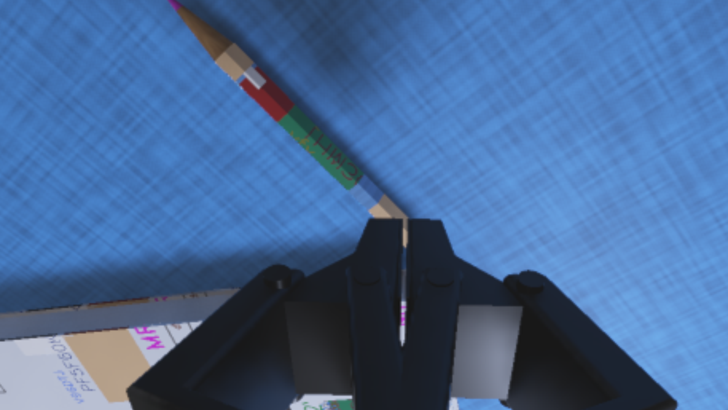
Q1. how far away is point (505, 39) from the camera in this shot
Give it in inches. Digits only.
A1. 4.8

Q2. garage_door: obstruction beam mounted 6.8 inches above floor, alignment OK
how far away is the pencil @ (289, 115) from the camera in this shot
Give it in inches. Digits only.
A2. 5.2

